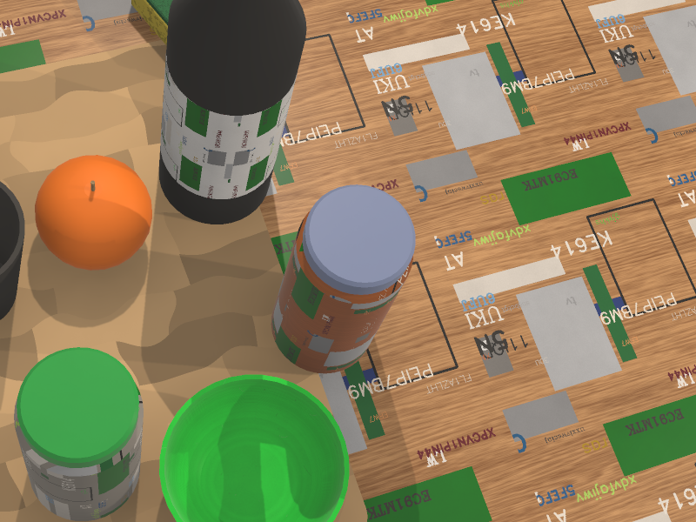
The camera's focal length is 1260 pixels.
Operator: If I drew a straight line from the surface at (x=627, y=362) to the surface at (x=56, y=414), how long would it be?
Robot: approximately 40.5 centimeters
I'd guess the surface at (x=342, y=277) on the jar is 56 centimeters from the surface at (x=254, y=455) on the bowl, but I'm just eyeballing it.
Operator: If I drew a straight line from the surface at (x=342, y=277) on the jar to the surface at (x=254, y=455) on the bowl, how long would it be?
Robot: approximately 16.5 centimeters
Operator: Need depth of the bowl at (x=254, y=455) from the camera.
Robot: approximately 78.9 centimeters
